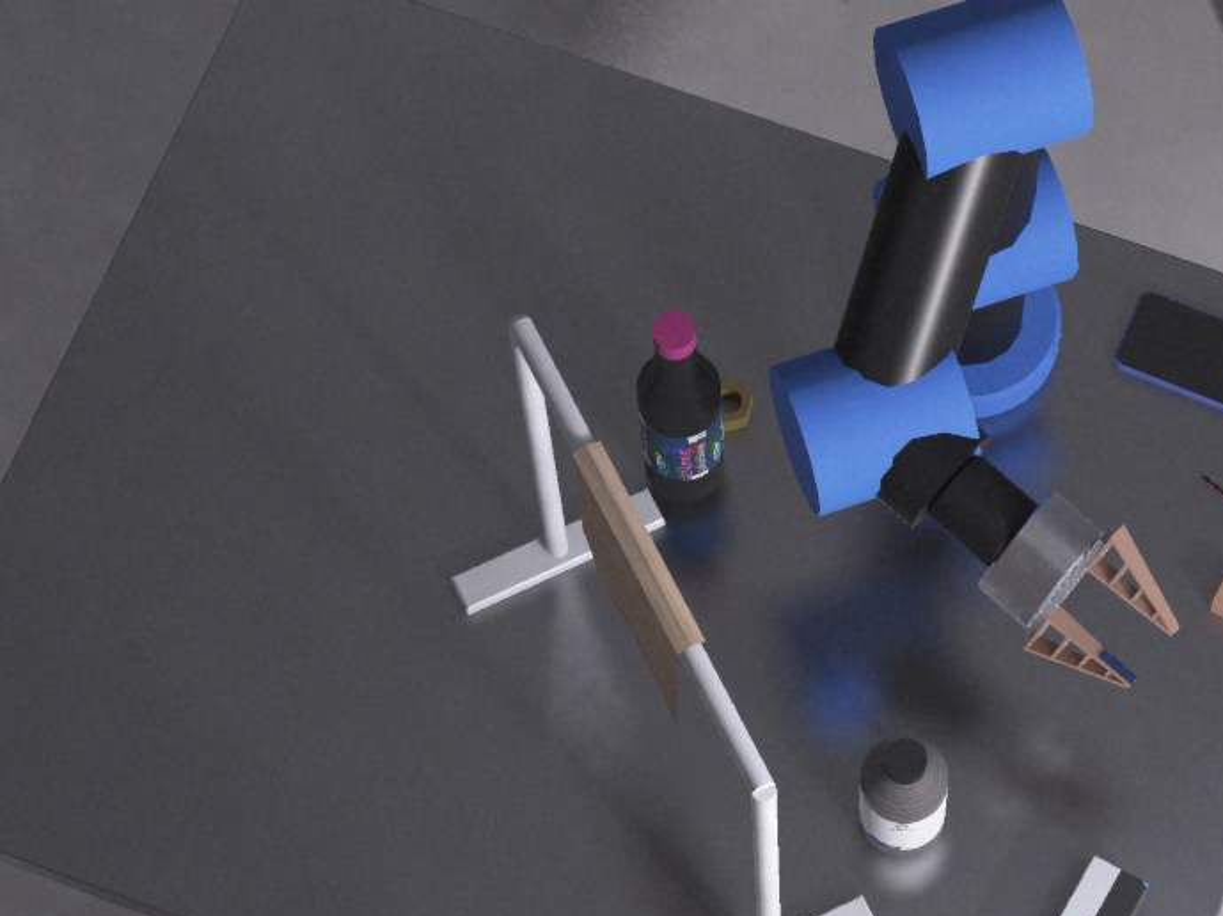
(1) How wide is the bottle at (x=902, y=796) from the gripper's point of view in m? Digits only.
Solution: 0.06
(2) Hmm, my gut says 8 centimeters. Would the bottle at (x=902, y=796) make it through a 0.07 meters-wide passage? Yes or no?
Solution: yes
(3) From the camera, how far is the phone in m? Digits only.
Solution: 2.83
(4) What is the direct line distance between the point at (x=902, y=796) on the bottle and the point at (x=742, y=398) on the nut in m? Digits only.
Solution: 0.37
